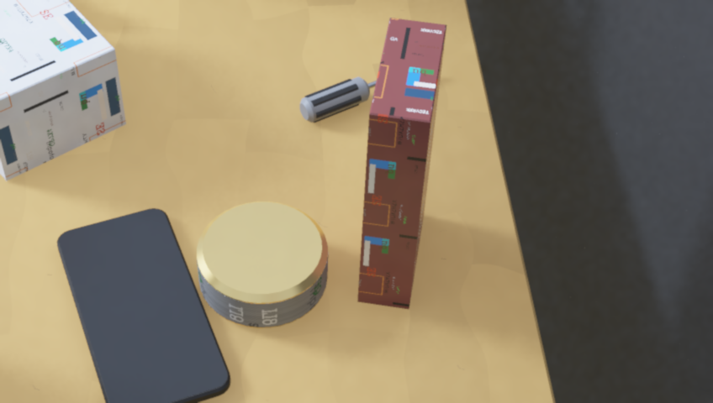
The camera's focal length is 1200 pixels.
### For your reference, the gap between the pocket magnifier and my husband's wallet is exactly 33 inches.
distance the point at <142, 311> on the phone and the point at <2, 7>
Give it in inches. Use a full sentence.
The straight-line distance between the point at <142, 311> on the phone and the point at <2, 7> is 10.1 inches.

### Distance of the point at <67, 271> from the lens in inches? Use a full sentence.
Relative to the camera, the point at <67, 271> sits at a depth of 31.1 inches.

